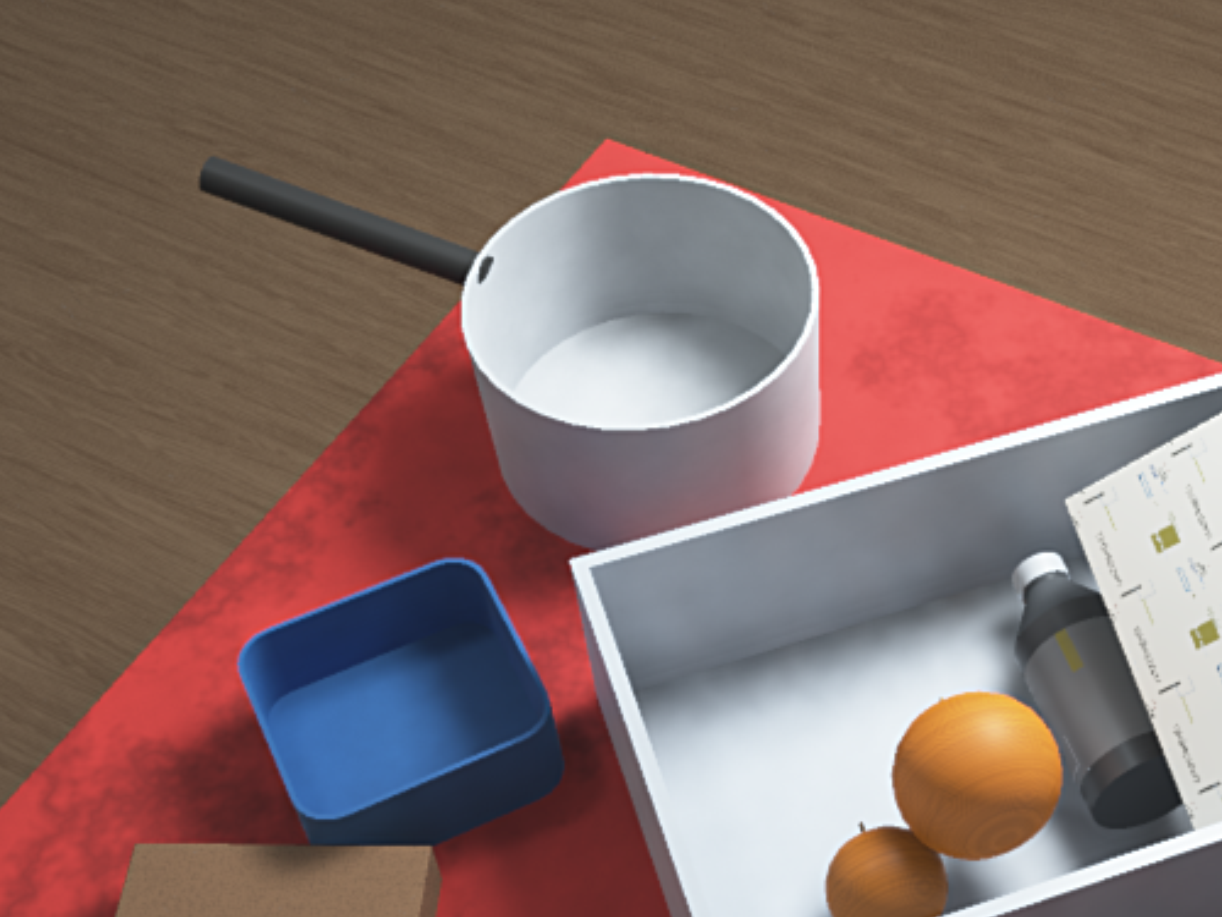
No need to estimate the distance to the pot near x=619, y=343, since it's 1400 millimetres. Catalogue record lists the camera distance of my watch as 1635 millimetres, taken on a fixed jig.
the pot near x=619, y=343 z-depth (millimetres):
1400
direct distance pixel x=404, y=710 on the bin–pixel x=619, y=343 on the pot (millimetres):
300
